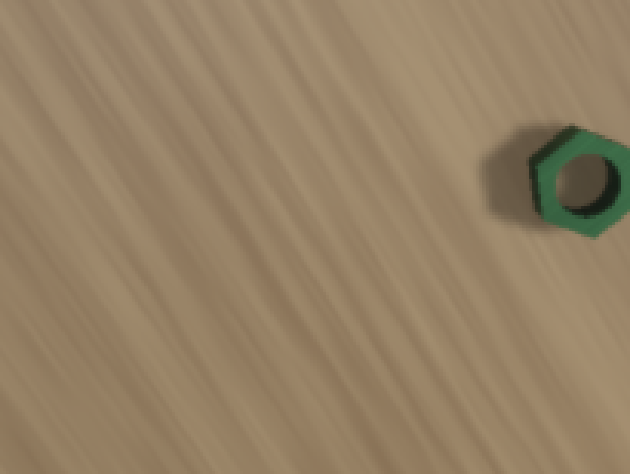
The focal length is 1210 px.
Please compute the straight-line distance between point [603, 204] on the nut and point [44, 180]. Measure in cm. 11
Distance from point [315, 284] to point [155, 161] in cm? 4
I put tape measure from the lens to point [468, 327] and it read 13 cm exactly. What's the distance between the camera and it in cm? 13
